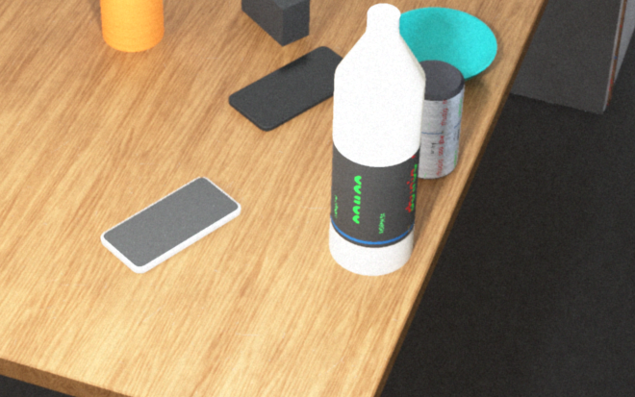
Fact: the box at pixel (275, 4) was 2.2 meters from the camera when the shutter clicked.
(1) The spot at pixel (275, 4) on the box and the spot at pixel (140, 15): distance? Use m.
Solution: Straight line: 0.16 meters.
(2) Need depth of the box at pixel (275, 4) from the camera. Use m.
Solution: That's 2.2 meters.
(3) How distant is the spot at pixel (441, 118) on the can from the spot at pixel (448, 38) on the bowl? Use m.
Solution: I get 0.25 meters.
